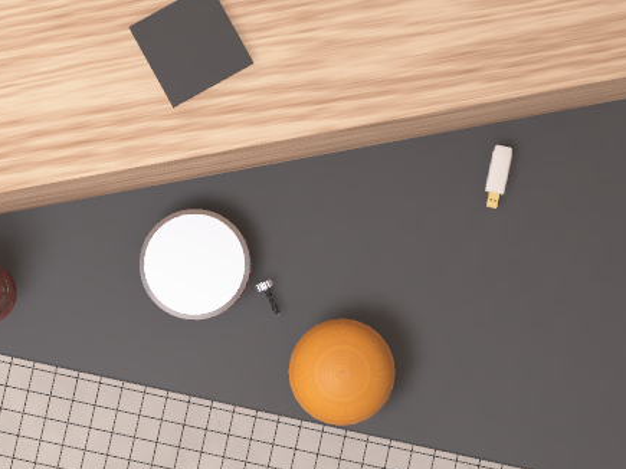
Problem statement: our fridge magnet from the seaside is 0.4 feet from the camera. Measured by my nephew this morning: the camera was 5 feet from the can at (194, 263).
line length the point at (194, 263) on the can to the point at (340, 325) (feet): 0.4
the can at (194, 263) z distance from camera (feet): 5
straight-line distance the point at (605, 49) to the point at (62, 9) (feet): 1.2
